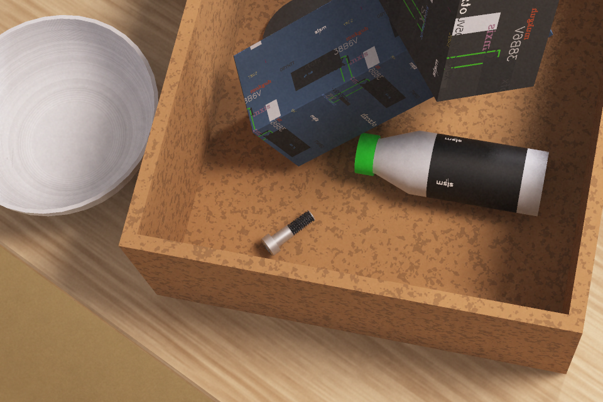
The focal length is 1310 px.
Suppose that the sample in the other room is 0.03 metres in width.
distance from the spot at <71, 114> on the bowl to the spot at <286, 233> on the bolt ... 0.2 metres
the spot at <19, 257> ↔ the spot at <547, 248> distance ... 0.39 metres
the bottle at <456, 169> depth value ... 0.92 metres
